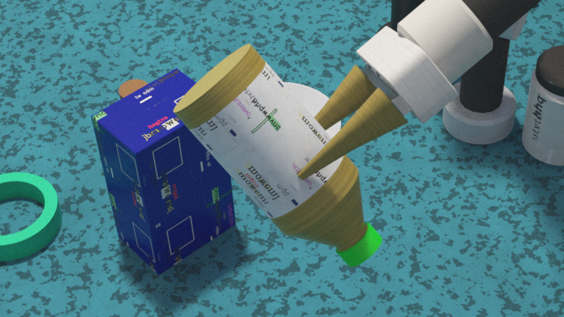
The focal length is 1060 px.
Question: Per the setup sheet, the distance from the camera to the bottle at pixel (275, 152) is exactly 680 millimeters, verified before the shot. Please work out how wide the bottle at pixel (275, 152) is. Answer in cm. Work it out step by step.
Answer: Depth = 68.0 cm (given)
Endpoints: (251, 198), (326, 131)
Apparent span = √((326 - 251)² + (198 - 131)²) = 101 px
Physical span = depth · apparent span / focal length = 68.0 · 101 / 1060 = 6.5 cm
